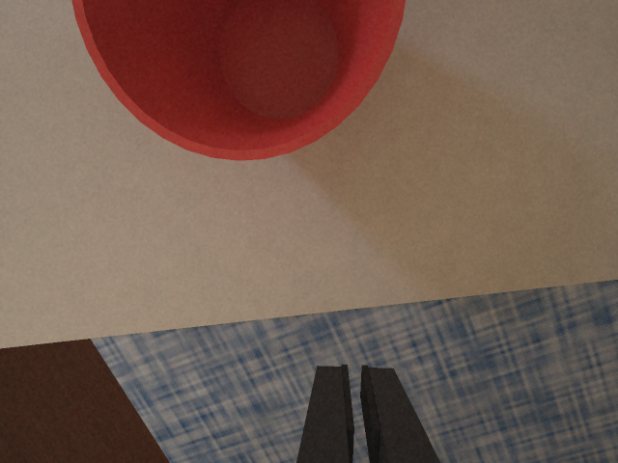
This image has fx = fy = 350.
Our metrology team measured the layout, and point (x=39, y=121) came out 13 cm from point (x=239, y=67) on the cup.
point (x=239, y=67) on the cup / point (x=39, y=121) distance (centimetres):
13
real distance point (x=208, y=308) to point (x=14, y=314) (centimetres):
14
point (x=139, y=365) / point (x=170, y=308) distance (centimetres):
6
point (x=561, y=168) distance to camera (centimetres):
20
